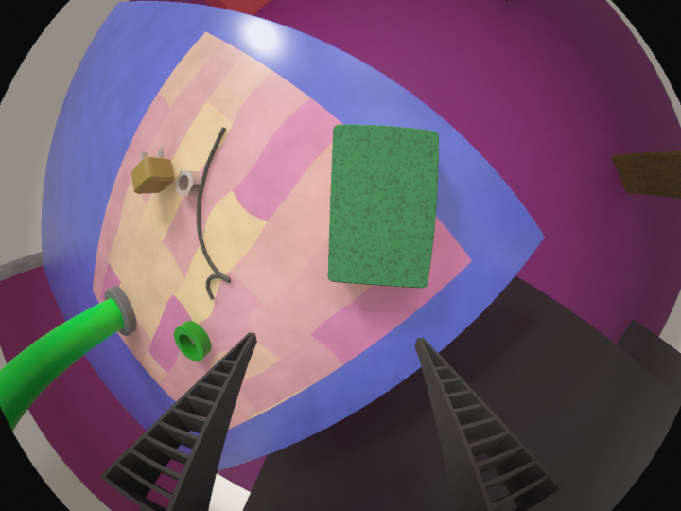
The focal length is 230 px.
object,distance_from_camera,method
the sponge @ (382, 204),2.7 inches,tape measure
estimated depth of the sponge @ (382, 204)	2.7 inches
